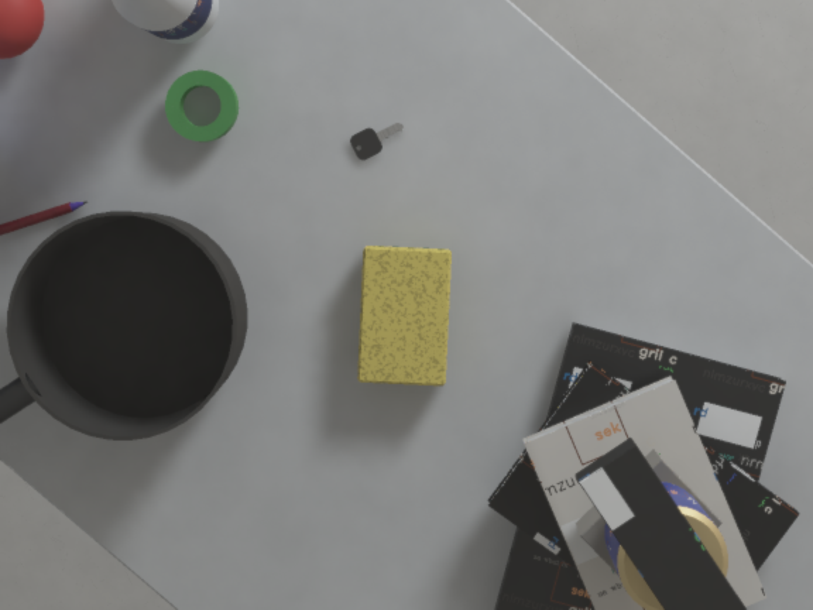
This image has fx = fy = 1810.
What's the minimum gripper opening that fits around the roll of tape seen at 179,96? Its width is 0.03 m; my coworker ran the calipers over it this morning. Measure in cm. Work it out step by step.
True size ≈ 3.0 cm (your figure)
There's nothing to calculate: the width is 3.0 cm.
